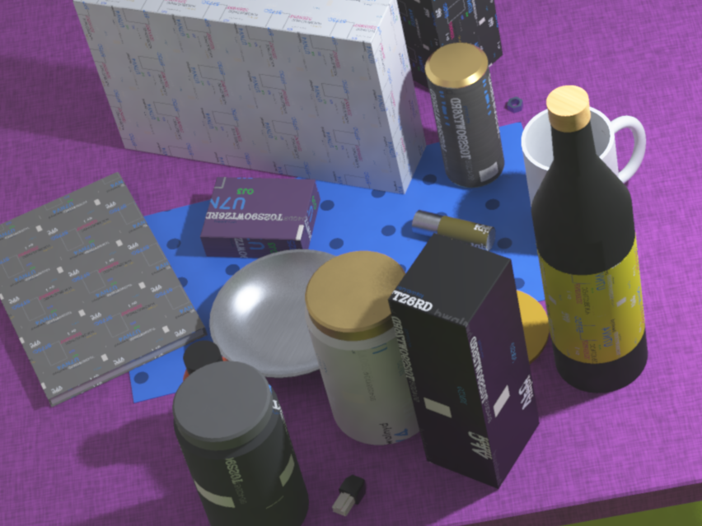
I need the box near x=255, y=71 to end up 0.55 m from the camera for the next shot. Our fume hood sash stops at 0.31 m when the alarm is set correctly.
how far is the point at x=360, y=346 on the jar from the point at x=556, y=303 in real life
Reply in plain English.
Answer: It's about 0.16 m.
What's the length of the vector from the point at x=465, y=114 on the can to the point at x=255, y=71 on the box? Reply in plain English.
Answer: roughly 0.18 m
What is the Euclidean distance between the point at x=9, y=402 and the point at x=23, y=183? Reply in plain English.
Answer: I'd say 0.25 m.
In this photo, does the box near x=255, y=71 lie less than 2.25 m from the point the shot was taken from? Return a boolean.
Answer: true
